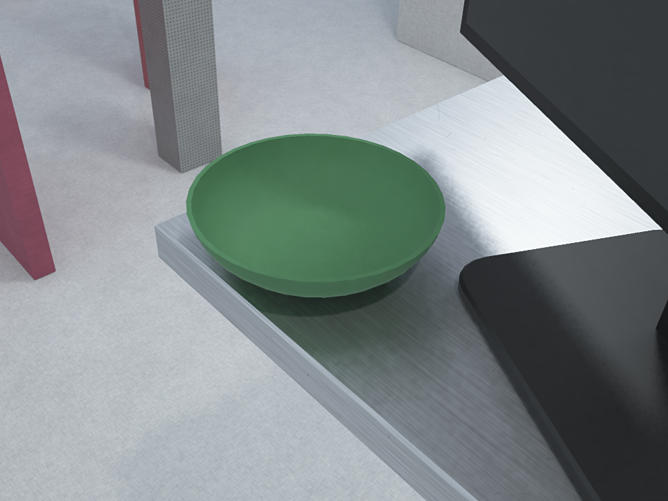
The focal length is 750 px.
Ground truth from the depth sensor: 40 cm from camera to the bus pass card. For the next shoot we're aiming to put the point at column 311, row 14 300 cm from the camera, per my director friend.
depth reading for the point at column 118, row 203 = 181 cm.
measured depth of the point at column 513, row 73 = 50.4 cm.
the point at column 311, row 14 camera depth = 280.8 cm.
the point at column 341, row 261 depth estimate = 45.9 cm.
